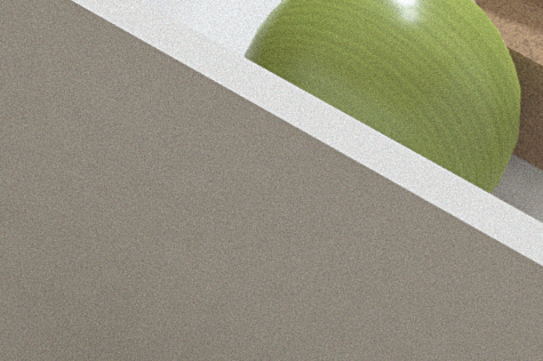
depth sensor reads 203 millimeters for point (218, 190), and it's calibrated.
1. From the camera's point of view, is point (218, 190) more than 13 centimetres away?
yes
